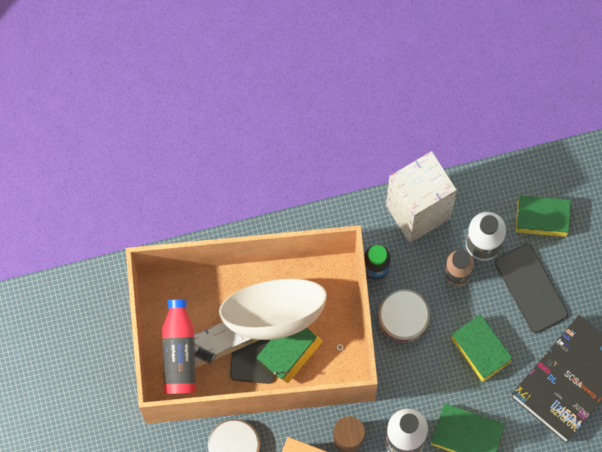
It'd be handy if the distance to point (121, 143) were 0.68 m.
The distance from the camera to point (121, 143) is 5.17 m.
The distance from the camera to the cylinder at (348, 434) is 4.15 m.
